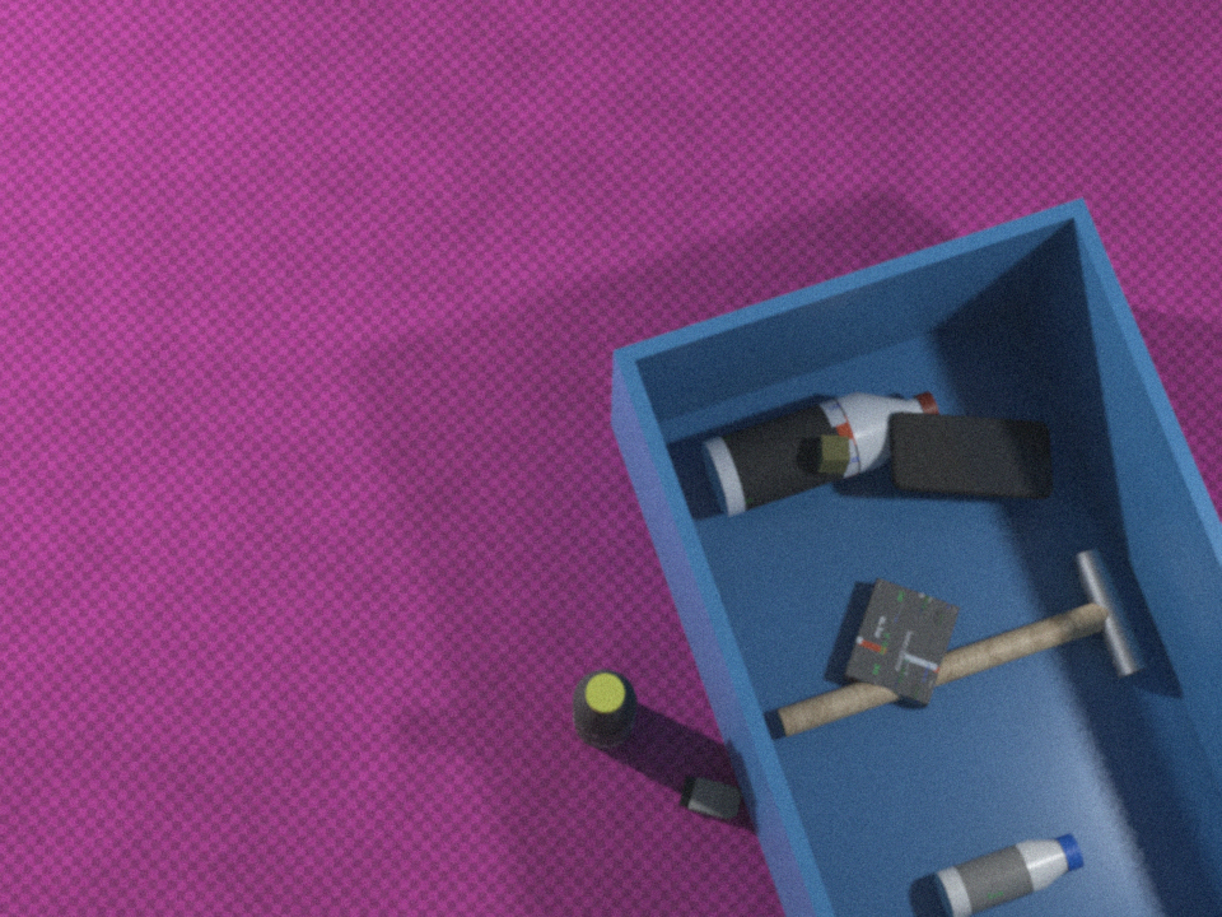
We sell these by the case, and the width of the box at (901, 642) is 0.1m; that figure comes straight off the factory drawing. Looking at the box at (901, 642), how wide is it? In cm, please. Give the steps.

True span = 10.0 cm (as stated)
No estimate is needed, so the answer is 10.0 cm.
